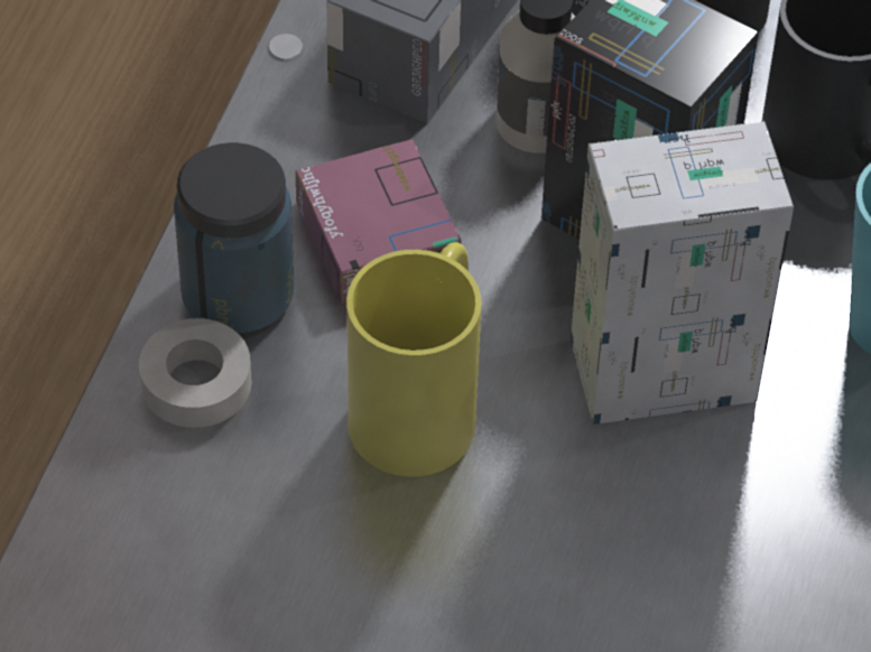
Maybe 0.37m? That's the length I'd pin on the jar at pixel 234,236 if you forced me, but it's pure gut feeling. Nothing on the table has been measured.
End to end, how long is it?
approx. 0.11m
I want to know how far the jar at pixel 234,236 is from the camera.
approx. 1.55m
